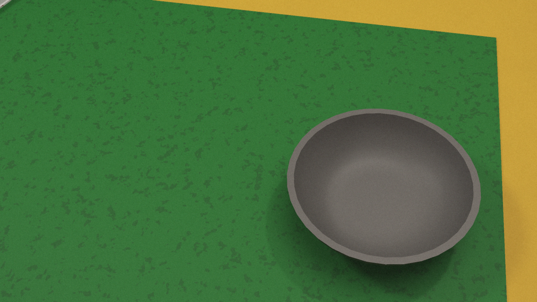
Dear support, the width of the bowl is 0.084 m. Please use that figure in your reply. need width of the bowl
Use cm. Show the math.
Real size = 8.4 cm (as stated)
No estimate is needed, so the answer is 8.4 cm.
